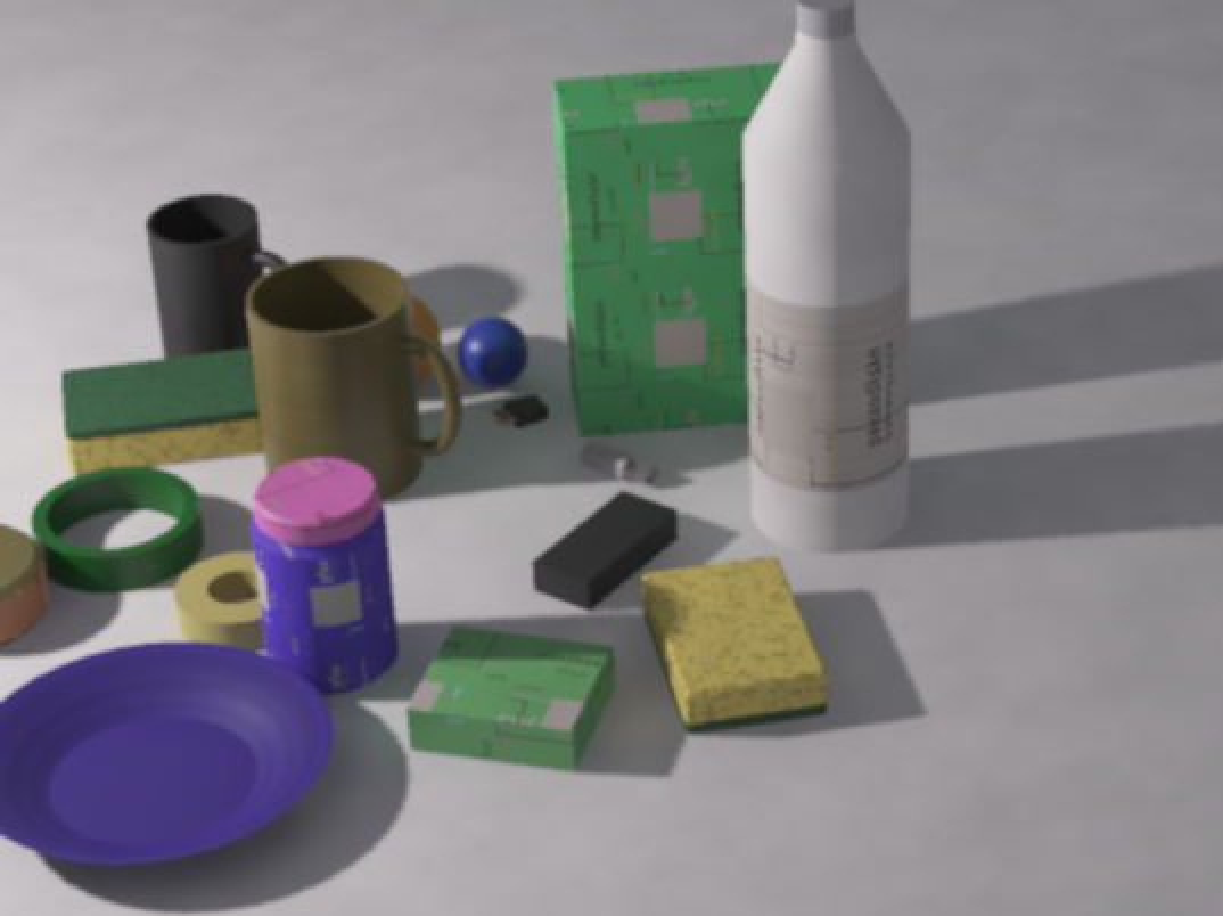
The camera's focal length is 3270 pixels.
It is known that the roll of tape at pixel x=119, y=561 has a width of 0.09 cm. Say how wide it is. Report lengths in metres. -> Roughly 0.09 m. The 0.09 cm figure must have the wrong number or unit.
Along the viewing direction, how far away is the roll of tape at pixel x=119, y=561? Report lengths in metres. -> around 1.78 m
